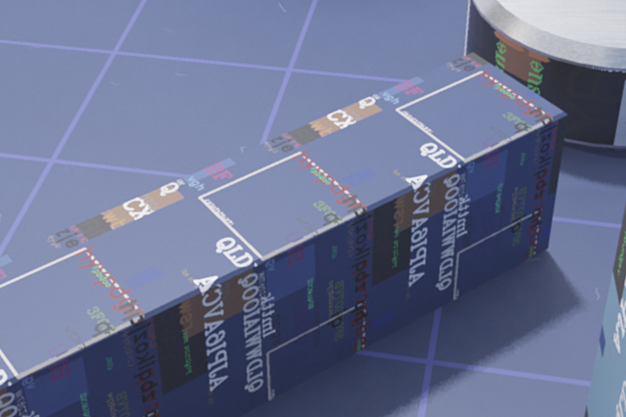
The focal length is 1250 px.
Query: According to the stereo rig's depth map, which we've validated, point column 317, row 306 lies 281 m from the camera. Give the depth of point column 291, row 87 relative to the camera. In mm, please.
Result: 388 millimeters
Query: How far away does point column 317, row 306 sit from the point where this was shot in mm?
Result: That 281 m doesn't fit this picture. I'd estimate 281 millimeters.
